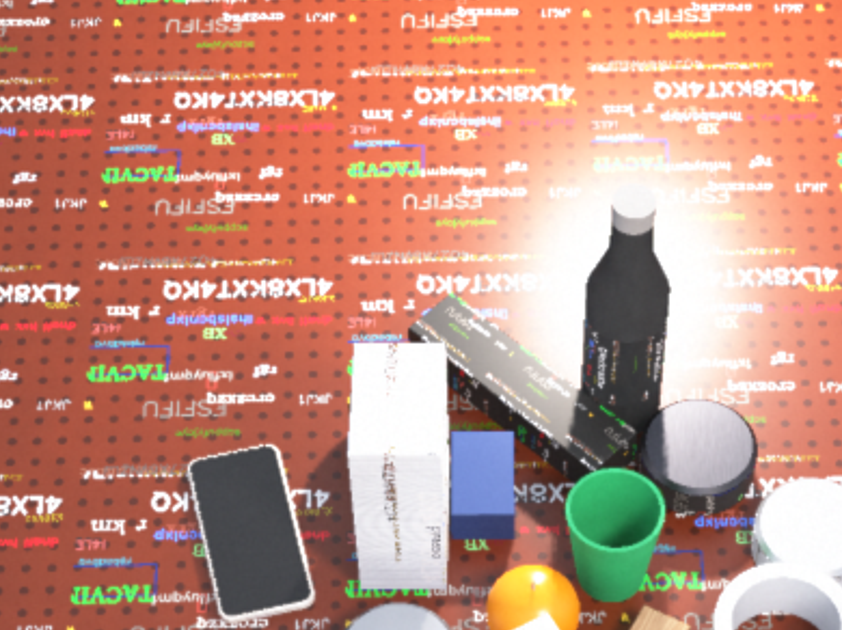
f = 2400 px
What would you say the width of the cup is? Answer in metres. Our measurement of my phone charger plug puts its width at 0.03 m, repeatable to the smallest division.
That'd be about 0.06 m.
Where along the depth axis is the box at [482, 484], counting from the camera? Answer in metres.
1.72 m from the camera.
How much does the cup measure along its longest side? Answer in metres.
close to 0.09 m
